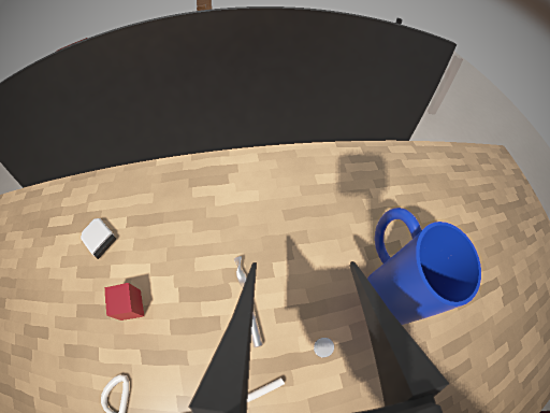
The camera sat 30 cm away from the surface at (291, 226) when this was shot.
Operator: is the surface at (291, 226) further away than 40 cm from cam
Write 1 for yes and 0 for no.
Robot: 0
